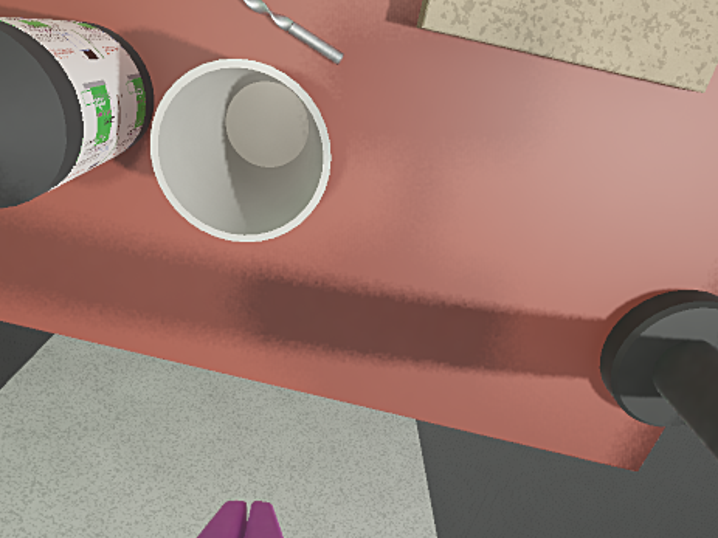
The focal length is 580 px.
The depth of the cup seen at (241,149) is 0.32 m.
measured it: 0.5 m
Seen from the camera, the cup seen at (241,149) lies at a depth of 0.5 m.
